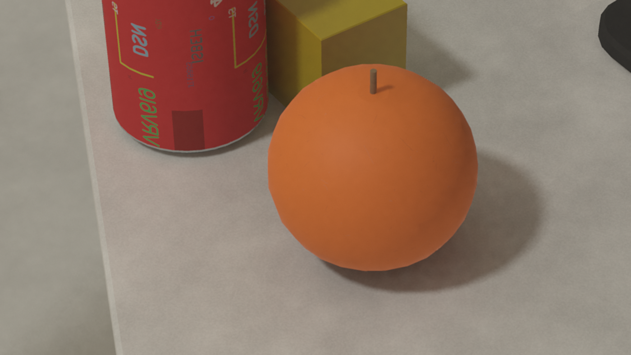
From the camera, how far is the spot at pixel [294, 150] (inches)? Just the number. 27.5
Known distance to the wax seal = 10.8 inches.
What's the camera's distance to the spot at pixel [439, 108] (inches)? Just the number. 27.7
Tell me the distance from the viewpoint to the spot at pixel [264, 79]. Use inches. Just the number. 31
